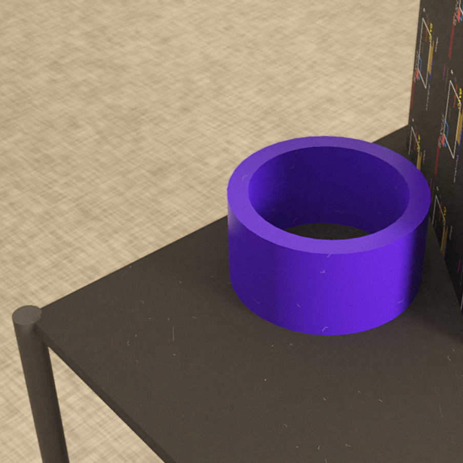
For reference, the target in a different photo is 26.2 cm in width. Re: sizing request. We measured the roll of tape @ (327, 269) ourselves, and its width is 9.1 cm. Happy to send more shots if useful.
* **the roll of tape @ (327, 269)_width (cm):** 9.1
